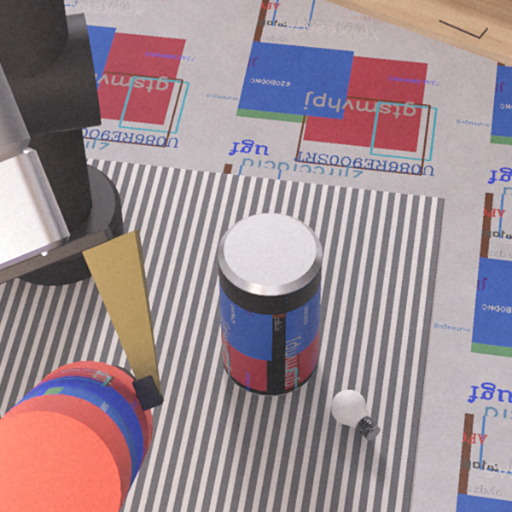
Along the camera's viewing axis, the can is 98.7 centimeters out.
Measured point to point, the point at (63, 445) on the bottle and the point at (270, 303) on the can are 40.8 centimeters apart.
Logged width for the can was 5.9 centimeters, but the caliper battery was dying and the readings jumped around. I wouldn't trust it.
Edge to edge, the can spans 6.4 centimeters.
